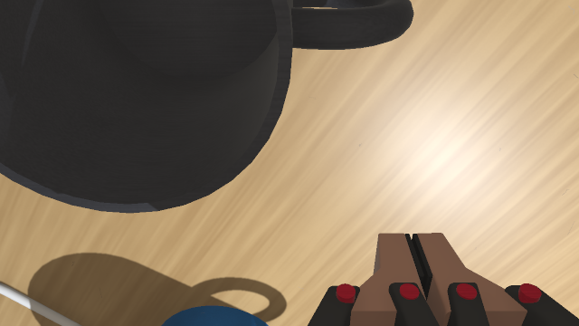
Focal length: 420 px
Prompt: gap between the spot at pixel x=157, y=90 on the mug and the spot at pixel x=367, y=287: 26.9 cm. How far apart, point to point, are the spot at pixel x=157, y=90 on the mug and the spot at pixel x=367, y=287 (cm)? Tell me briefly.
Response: Straight line: 26.9 cm.

